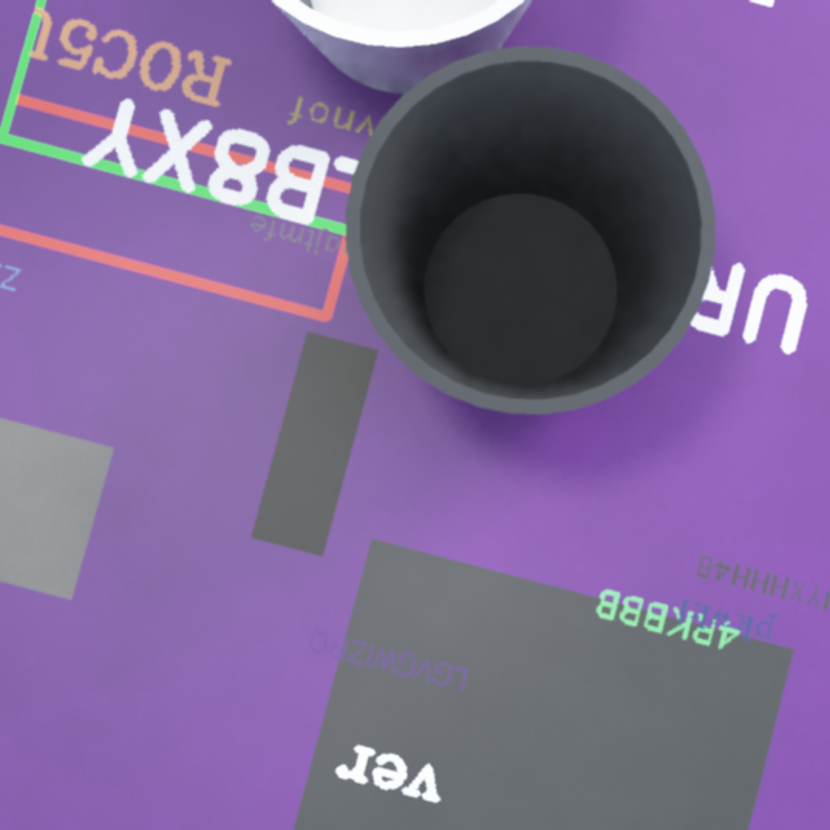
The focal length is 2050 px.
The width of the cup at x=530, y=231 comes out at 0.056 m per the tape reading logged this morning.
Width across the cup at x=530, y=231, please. 0.056 m
